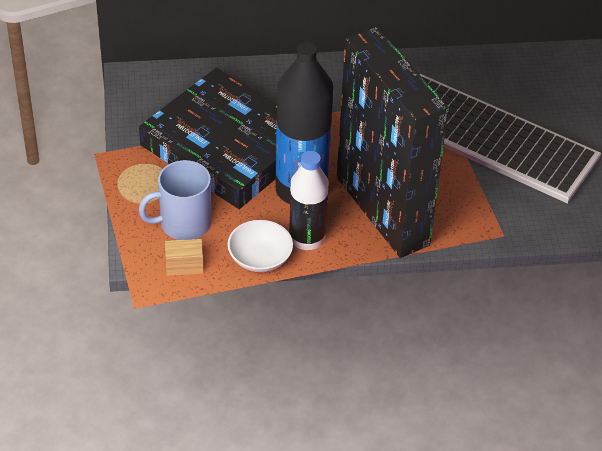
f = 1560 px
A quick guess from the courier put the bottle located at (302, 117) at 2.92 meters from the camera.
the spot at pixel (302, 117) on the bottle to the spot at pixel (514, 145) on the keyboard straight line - 0.44 meters
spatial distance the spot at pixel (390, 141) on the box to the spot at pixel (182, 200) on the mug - 0.34 meters
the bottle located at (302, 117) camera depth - 2.44 meters
